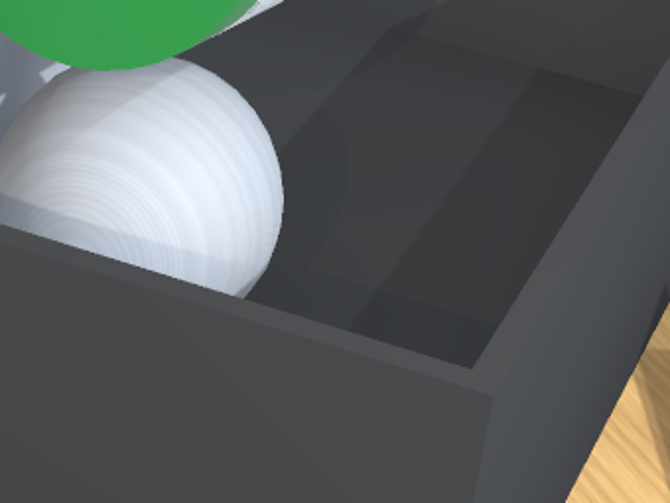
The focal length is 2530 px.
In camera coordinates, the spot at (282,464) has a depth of 0.384m.
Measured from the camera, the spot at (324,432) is 0.378m away.
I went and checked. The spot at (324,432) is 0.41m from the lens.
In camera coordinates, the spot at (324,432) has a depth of 0.41m.
